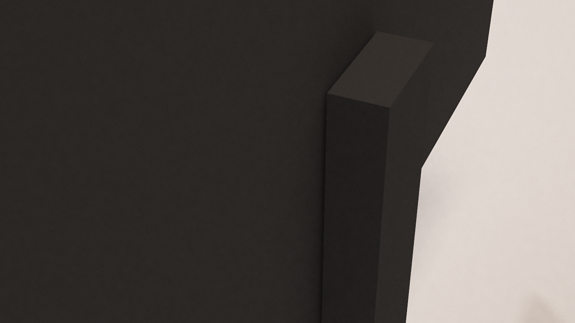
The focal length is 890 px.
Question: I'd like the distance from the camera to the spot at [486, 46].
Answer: 63.8 cm

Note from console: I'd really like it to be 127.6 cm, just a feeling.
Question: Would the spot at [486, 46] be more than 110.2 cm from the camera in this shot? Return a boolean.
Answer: False

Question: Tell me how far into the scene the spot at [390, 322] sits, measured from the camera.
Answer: 42.4 cm

